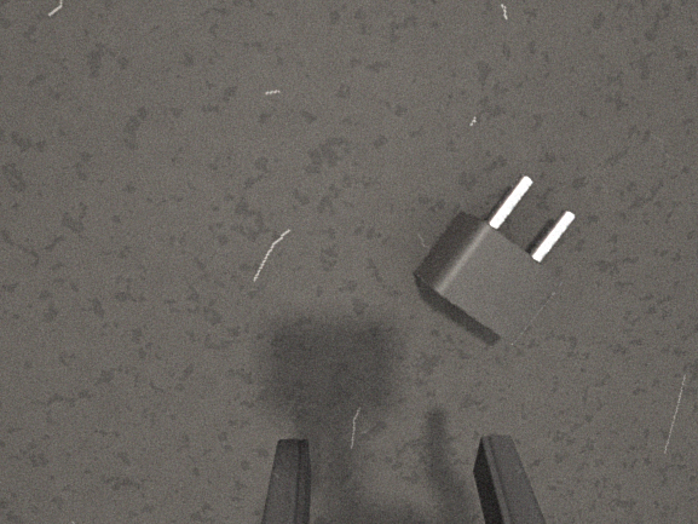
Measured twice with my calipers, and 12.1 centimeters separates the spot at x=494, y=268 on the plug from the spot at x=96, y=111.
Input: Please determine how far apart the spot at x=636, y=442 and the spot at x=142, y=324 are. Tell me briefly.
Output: 19.3 centimeters
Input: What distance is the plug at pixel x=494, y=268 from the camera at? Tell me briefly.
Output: 14.7 centimeters.
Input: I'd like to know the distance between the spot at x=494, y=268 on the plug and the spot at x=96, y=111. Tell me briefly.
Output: That's given as 12.1 centimeters.
